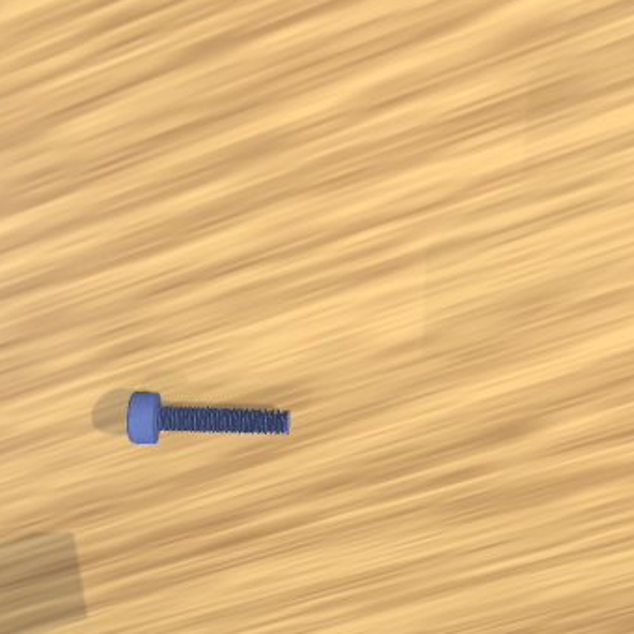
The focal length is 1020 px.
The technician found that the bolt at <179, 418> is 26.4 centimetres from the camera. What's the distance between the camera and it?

26.4 centimetres.

